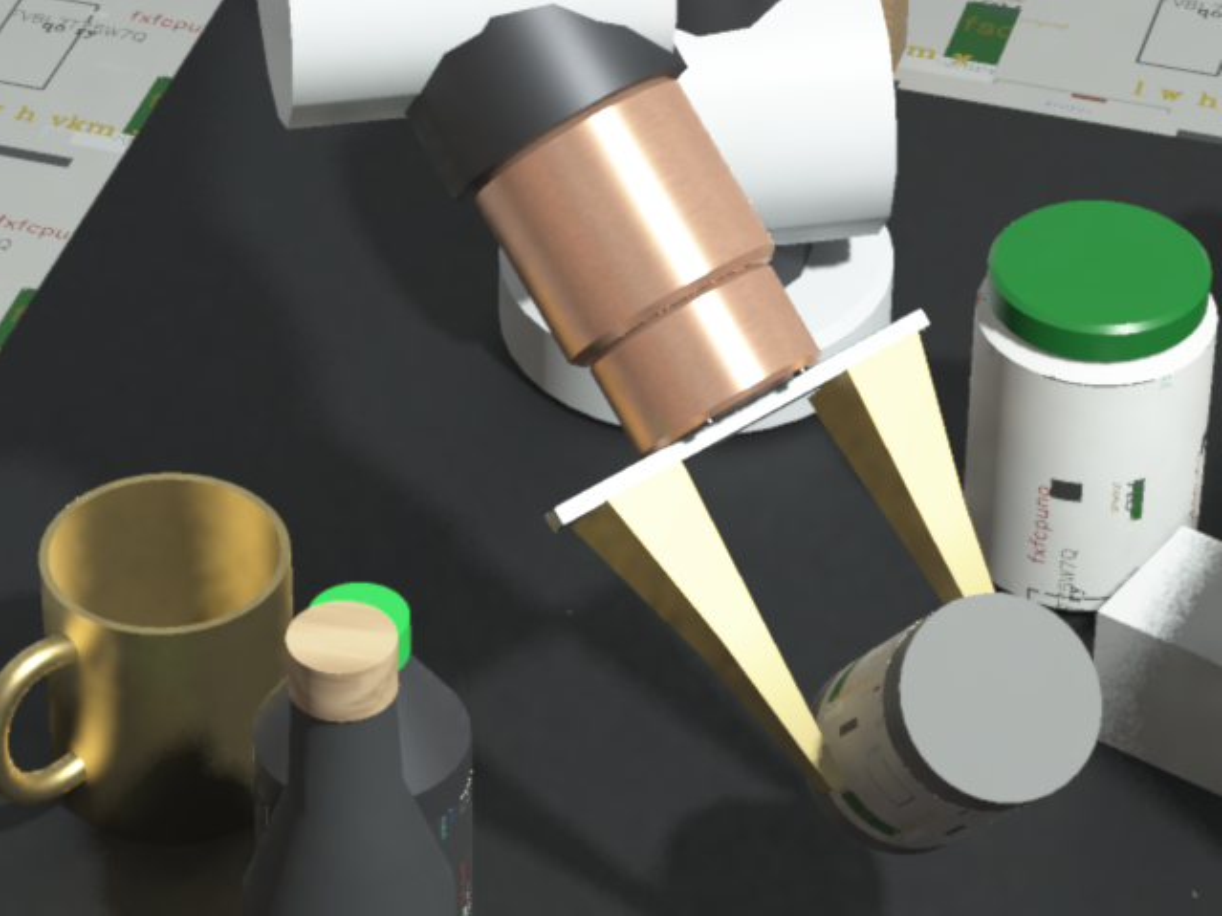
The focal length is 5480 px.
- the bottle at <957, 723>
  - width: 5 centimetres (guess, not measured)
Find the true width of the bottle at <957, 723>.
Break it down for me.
Depth ~ 157.0 cm
Edge pixels: (896, 634), (1004, 815)
Apparent span = sqrt((1004 - 896)**2 + (815 - 634)**2) = 211 px
Real span = depth * apparent span / focal length = 157.0 * 211 / 5480 = 6.0 cm
